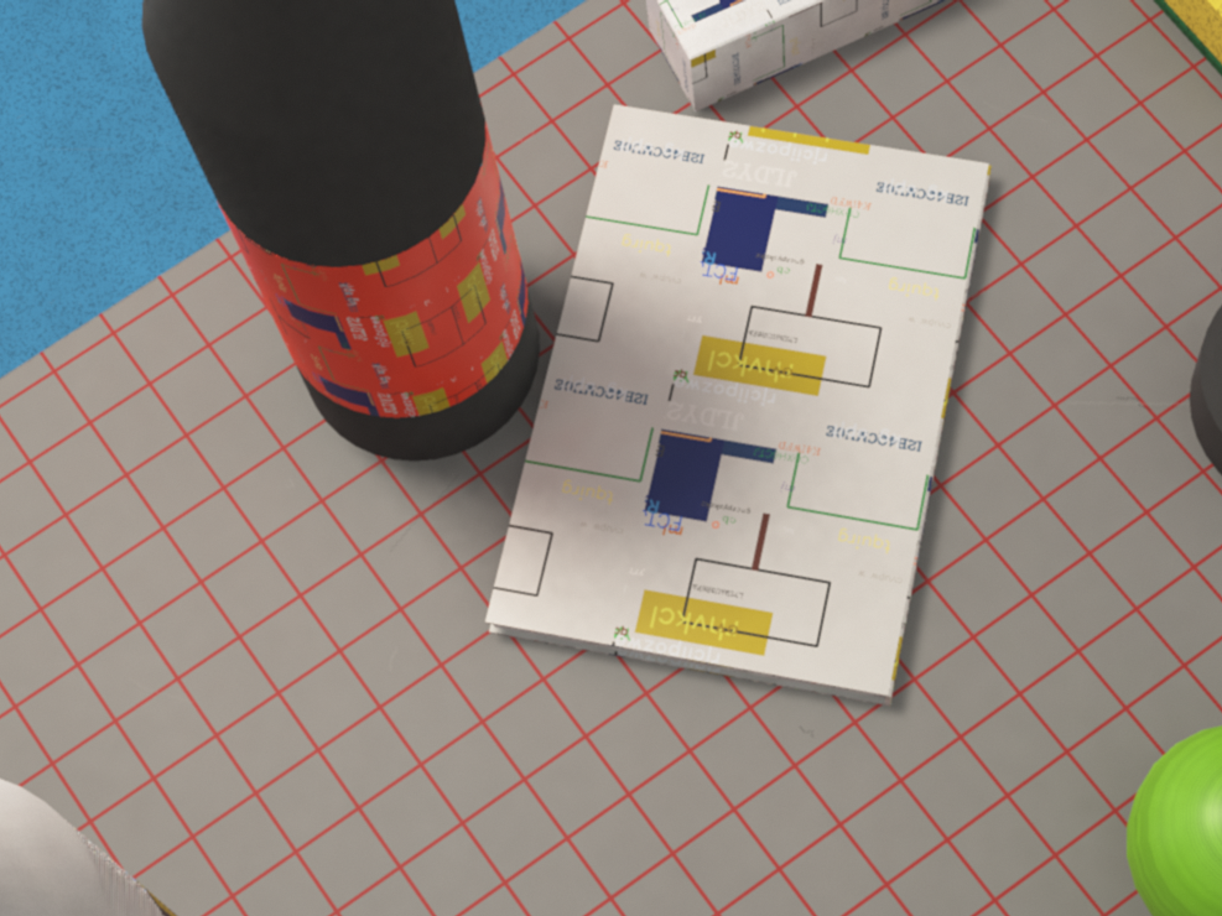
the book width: 14.4 cm
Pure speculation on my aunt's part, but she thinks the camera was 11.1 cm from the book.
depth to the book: 89.6 cm
